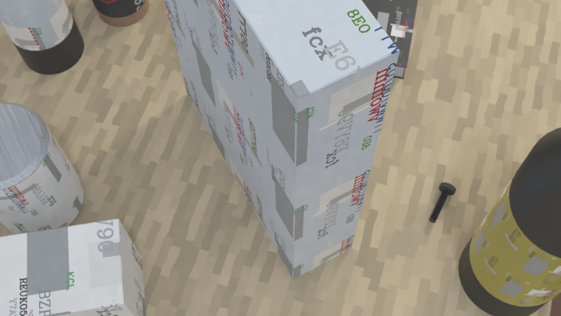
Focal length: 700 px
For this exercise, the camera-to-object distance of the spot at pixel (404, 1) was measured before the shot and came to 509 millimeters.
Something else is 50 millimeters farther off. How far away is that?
559 millimeters
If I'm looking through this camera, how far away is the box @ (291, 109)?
255 millimeters
